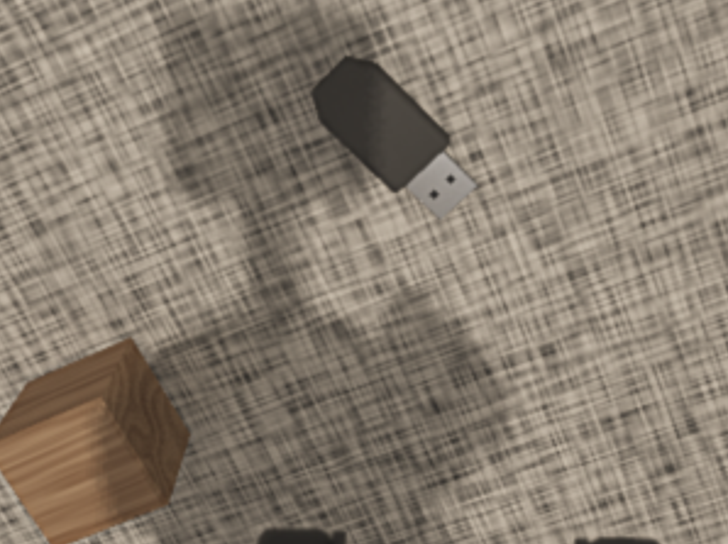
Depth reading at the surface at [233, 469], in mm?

255 mm.

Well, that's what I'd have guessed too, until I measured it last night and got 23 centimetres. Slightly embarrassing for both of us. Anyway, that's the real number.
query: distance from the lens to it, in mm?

230 mm.

